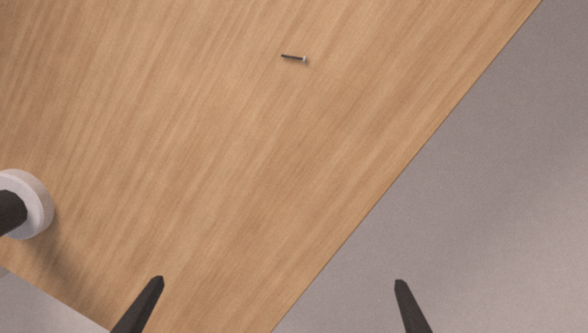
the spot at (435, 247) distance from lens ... 1306 millimeters
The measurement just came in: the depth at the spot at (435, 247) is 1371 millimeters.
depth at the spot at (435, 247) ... 1371 millimeters
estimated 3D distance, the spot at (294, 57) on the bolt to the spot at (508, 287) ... 1382 millimeters
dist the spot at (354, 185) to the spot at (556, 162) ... 1115 millimeters
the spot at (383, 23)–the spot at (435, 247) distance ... 1165 millimeters
